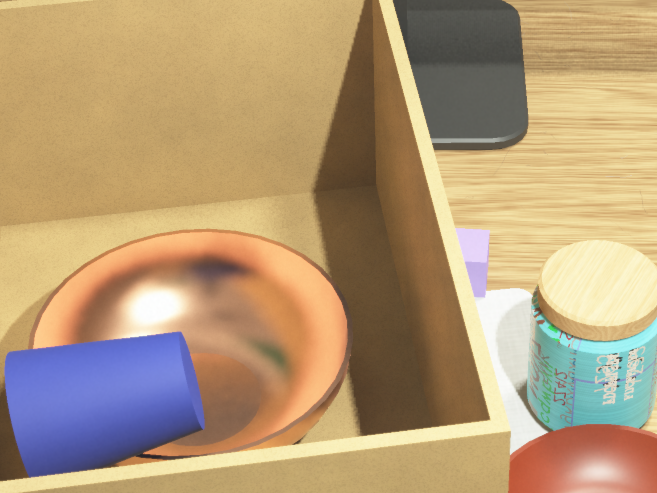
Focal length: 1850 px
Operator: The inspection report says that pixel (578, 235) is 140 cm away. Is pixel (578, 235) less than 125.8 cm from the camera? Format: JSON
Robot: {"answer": false}
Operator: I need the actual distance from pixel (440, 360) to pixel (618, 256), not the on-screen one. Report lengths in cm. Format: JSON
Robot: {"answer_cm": 14.1}
